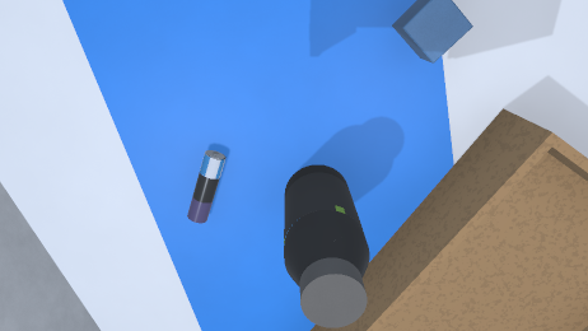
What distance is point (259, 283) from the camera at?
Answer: Maybe 12.8 inches.
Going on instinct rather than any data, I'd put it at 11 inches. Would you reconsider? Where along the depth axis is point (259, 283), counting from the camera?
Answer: The camera is 12.8 inches from point (259, 283).
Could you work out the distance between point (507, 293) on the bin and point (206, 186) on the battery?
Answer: My estimate is 9.5 inches.
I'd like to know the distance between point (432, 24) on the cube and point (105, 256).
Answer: 10.8 inches or so.
